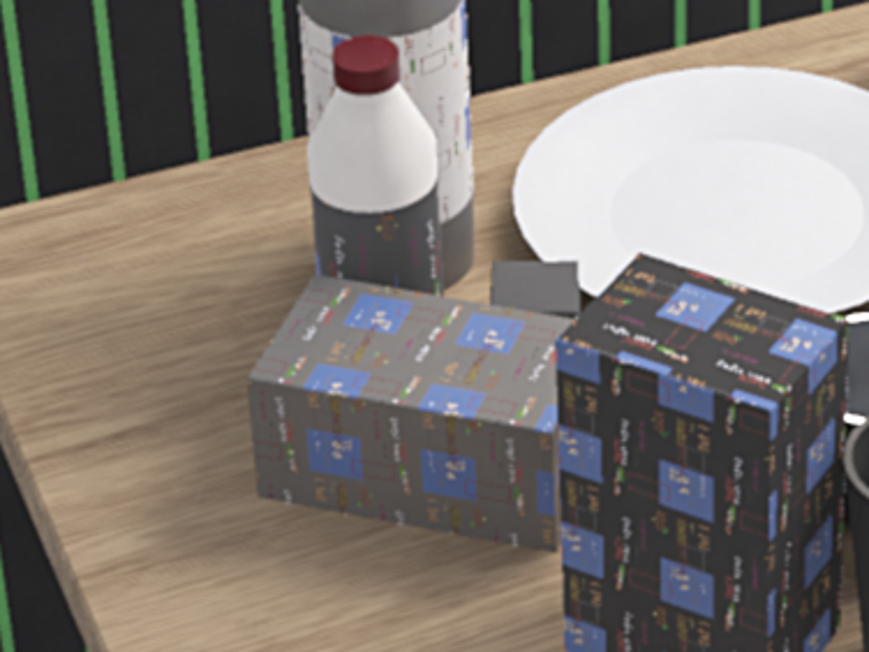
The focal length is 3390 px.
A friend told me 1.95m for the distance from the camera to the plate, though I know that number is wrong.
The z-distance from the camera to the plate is 1.71m.
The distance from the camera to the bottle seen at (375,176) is 1.51m.
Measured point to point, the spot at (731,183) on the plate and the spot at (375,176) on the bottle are 0.25m apart.
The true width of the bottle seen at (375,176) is 0.06m.
